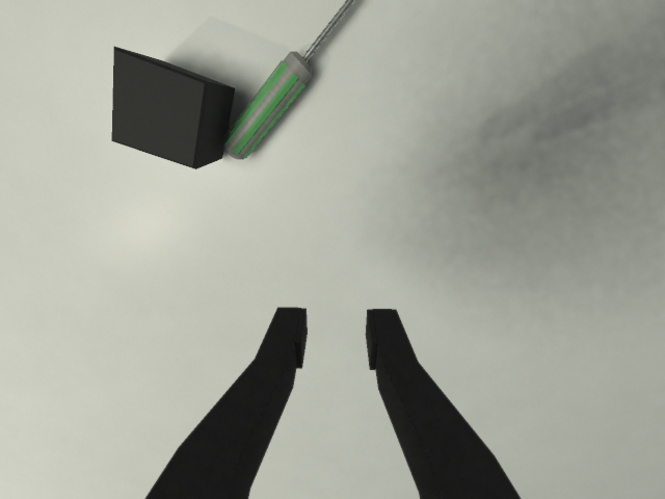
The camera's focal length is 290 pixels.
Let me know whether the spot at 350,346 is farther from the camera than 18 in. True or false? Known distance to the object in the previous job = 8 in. false
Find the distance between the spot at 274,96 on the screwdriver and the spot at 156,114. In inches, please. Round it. ~3 in
